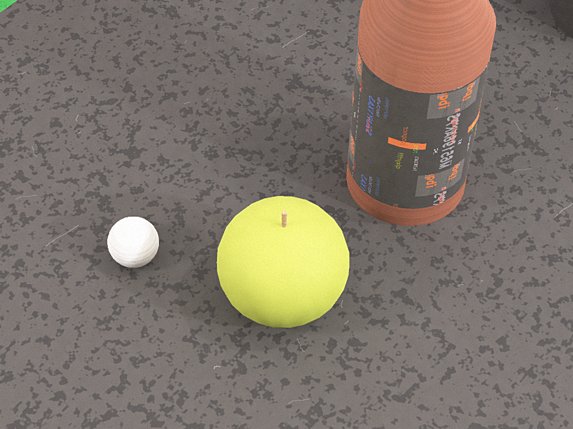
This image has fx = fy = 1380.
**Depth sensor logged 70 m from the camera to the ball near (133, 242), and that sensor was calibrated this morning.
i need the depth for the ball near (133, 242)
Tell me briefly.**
That 70 m doesn't fit this picture. I'd estimate 69.5 cm.

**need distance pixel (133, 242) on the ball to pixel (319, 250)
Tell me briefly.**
Roughly 10.1 cm.

